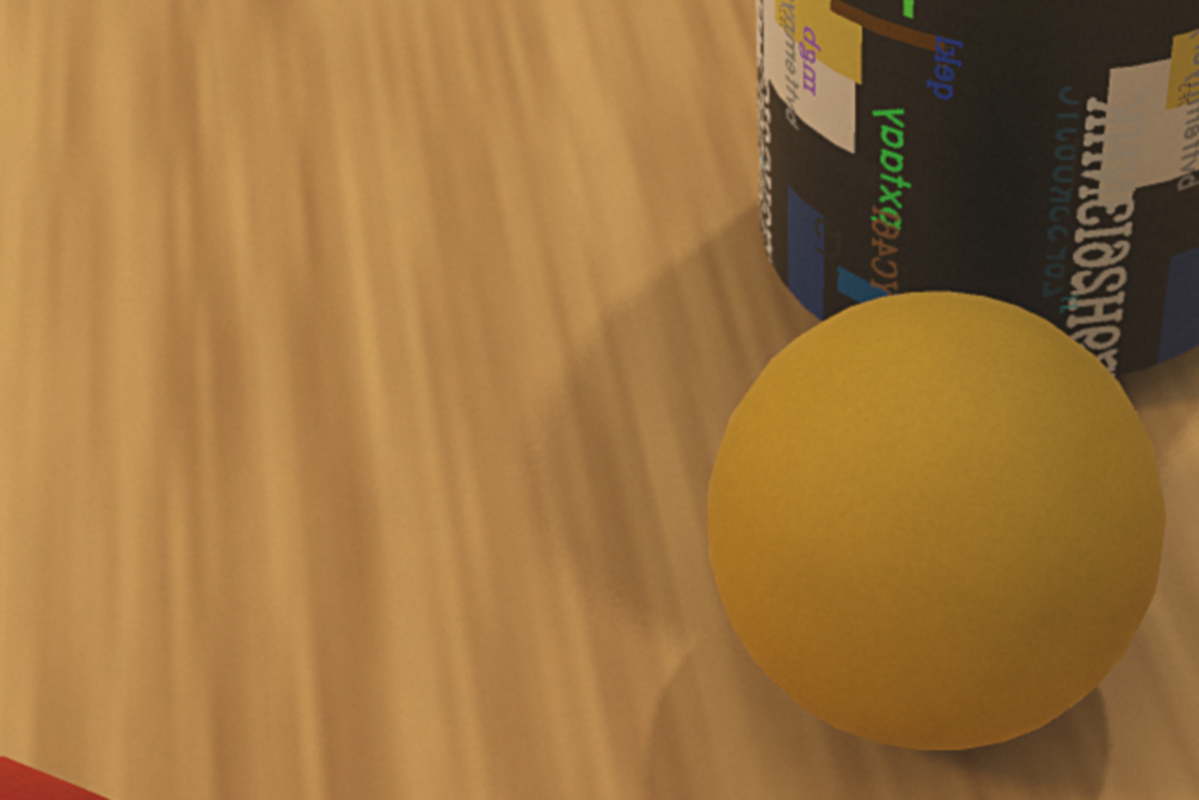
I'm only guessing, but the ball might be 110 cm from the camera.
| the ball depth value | 21.2 cm |
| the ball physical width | 4.2 cm |
